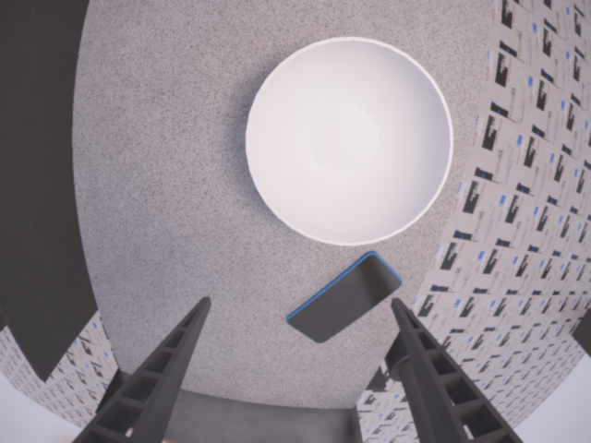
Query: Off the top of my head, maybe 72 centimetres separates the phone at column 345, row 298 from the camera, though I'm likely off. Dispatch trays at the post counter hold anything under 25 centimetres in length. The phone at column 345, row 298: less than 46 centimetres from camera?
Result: yes
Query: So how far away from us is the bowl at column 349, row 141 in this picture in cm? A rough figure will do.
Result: 28 centimetres
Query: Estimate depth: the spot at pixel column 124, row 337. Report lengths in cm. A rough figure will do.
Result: 40 centimetres
